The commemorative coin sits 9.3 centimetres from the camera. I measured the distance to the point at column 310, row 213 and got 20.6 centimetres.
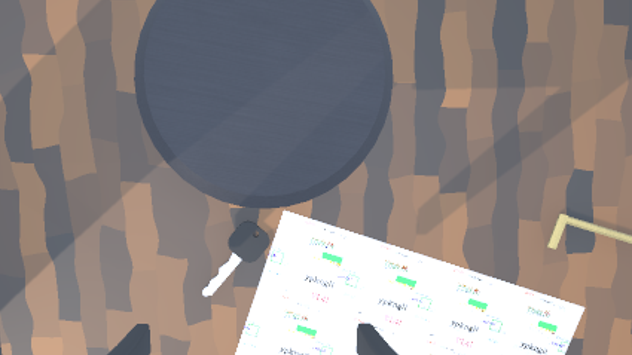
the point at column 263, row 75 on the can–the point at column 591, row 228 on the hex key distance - 24.4 centimetres
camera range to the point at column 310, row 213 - 20.6 centimetres
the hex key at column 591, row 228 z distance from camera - 23.9 centimetres
